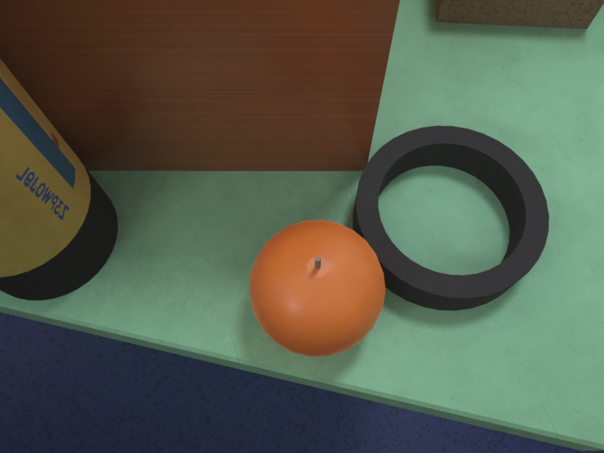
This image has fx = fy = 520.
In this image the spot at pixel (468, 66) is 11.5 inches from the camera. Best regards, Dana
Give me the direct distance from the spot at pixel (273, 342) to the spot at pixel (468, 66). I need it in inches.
I get 7.4 inches.
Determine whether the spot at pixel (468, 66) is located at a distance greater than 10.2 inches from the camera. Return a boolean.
true
